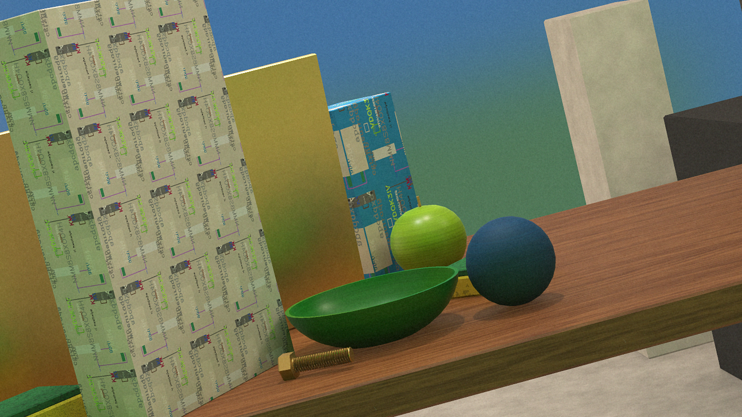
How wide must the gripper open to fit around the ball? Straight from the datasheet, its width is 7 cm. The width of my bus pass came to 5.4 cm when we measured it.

According to the information above, 7 cm.

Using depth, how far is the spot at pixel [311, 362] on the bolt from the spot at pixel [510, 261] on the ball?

17 cm

